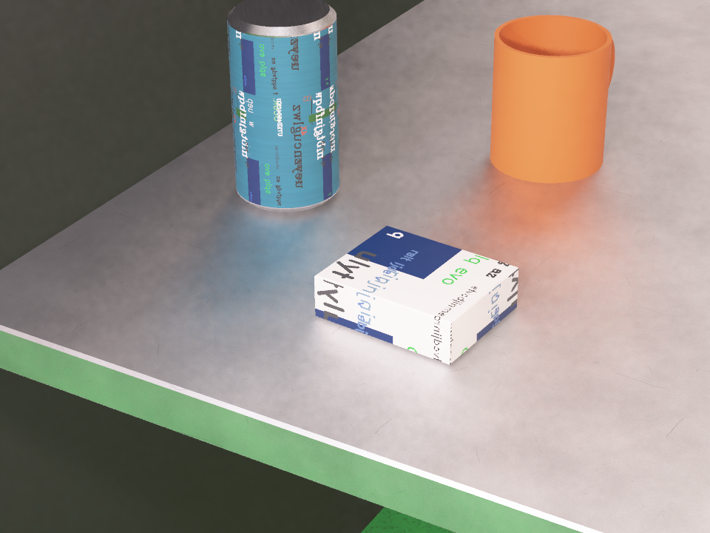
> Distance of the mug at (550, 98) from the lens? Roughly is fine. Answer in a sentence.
Relative to the camera, the mug at (550, 98) sits at a depth of 97 centimetres.
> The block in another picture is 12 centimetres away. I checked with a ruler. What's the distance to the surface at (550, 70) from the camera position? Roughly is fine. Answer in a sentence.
The camera is separated from the surface at (550, 70) by 96 centimetres.
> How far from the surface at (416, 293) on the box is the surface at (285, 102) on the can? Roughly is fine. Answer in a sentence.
The direct distance between the surface at (285, 102) on the can and the surface at (416, 293) on the box works out to 17 centimetres.
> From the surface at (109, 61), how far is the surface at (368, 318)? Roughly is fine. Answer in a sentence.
The segment joining the surface at (109, 61) and the surface at (368, 318) has a length of 43 centimetres.
